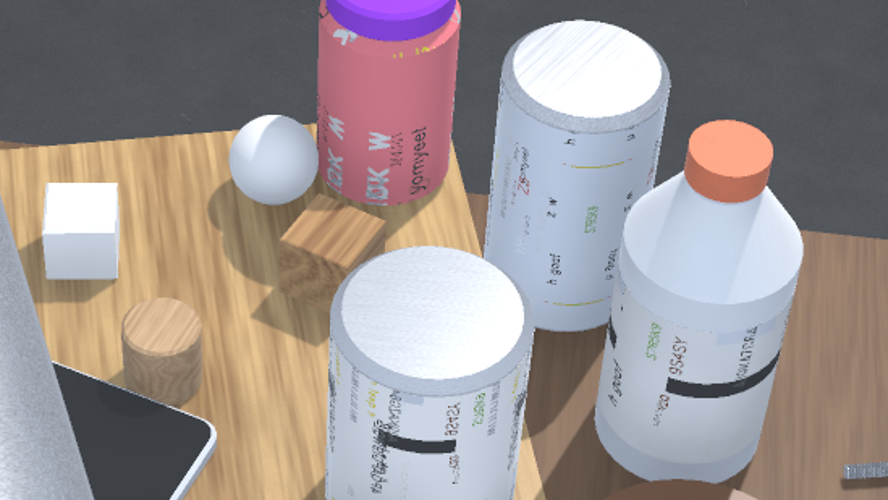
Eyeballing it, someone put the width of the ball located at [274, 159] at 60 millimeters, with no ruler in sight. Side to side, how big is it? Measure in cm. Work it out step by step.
Distance ≈ 101.8 cm
Edges: (230, 160), (317, 160)
Apparent size = 317 - 230 = 87 px
Focal length ≈ 2320 px
True size = distance * apparent size / focal length = 101.8 * 87 / 2320 = 3.8 cm
